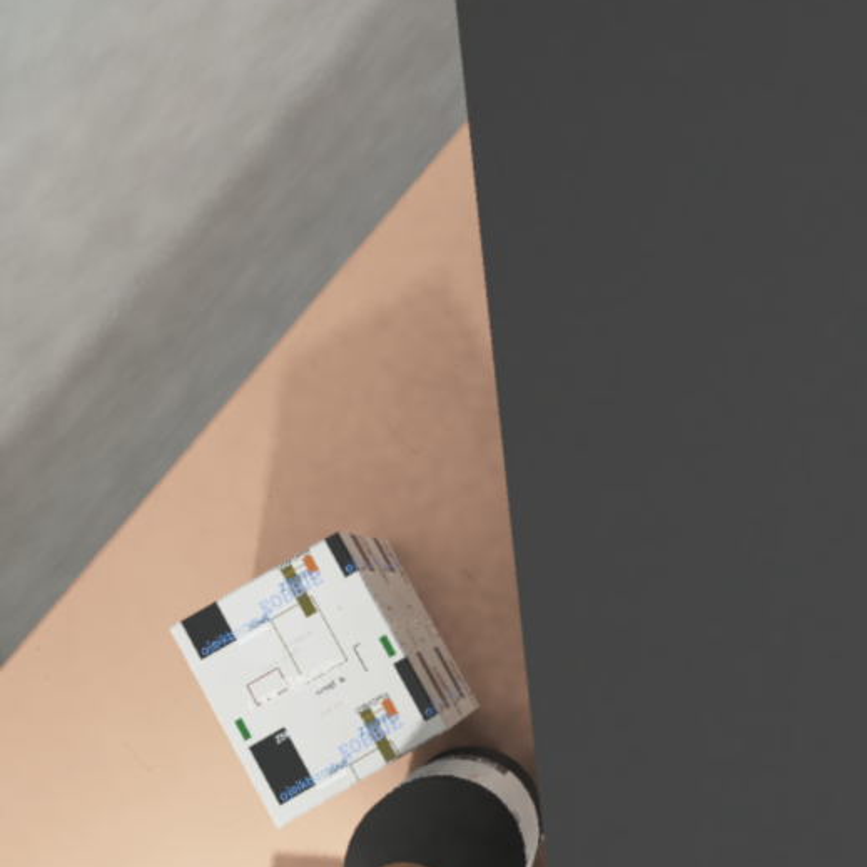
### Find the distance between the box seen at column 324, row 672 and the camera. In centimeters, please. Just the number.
62.2

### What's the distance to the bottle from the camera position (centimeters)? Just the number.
54.4

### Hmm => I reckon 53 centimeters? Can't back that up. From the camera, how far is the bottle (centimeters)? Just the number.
54.4

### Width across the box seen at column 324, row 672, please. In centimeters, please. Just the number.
7.8

